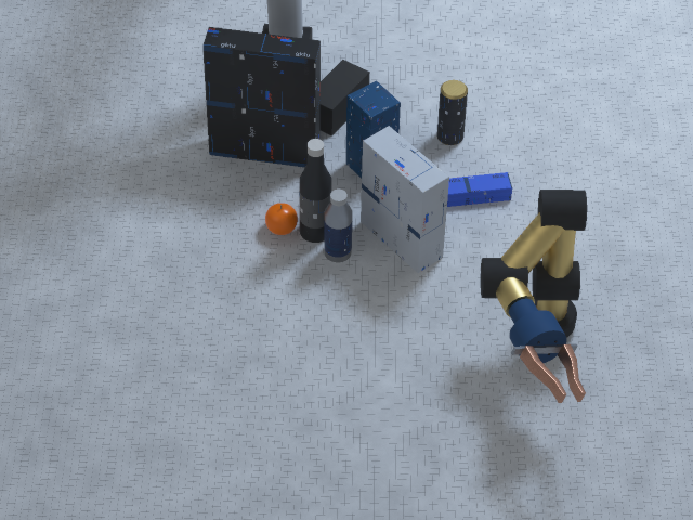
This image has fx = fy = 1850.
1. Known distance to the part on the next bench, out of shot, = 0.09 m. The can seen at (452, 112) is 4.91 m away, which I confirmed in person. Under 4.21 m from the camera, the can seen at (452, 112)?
Nope
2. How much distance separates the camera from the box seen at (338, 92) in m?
5 m
